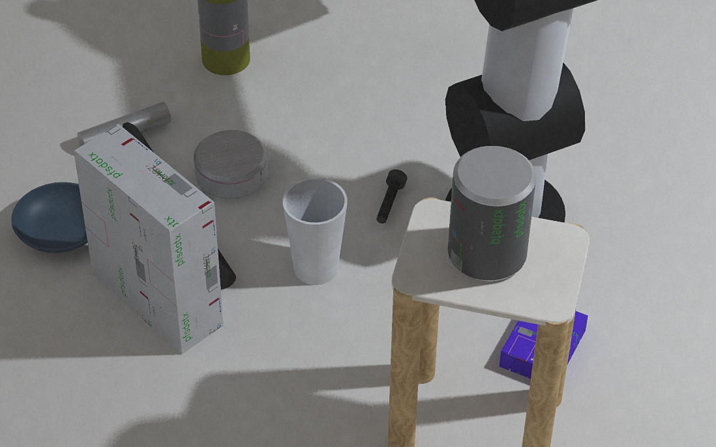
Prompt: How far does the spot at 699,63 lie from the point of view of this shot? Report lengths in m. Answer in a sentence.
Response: That's 2.24 meters.

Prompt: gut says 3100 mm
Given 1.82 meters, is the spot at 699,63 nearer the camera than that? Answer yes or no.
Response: No

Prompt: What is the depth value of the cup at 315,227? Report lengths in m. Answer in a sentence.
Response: The camera is 1.9 meters from the cup at 315,227.

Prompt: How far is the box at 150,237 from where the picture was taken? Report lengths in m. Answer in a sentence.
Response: I'd say 1.81 meters.

